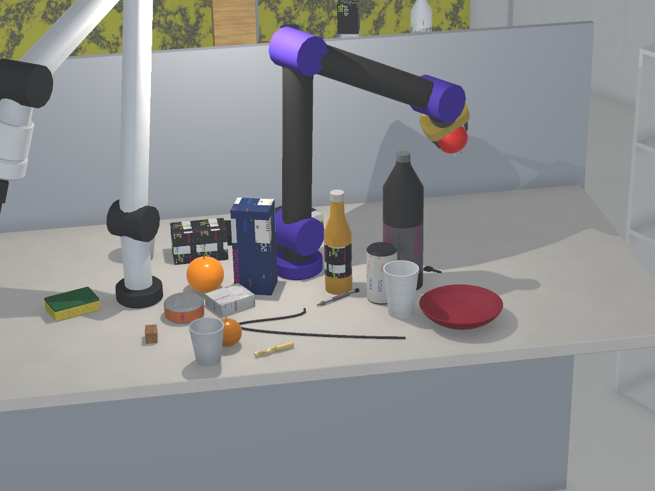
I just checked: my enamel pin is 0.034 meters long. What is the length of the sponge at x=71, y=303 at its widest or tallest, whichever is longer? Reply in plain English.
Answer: Around 0.11 meters, longest side.
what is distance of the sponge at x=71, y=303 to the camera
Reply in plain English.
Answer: About 3.14 meters.
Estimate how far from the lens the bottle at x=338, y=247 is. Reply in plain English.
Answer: 3.16 meters.
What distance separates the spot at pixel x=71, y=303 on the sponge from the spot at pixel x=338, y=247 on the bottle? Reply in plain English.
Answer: Just about 0.58 meters.
